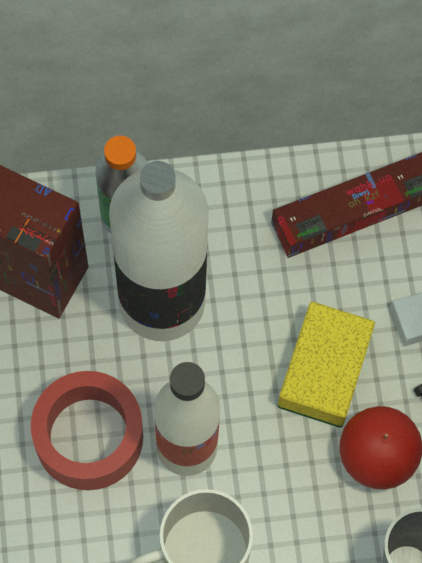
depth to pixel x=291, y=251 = 168 centimeters.
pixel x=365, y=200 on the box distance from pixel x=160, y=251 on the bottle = 32 centimeters.
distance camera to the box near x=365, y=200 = 168 centimeters.
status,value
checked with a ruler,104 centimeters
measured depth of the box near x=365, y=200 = 104 centimeters.
